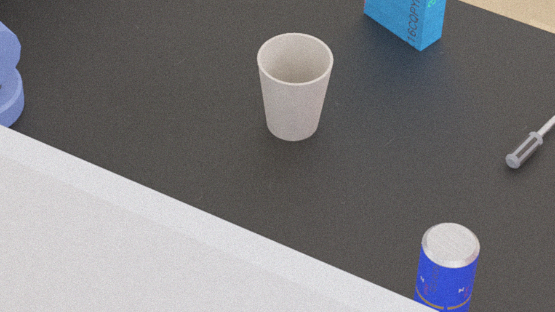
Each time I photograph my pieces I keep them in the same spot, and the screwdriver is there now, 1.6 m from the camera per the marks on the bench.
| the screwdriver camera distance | 1.6 m |
